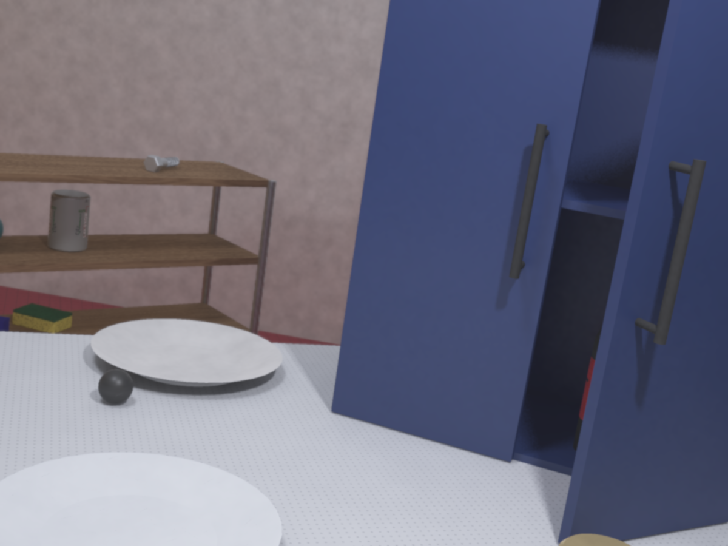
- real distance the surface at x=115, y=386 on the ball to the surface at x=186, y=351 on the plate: 0.224 m
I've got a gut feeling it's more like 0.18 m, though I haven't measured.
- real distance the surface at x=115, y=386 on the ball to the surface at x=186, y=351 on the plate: 0.224 m
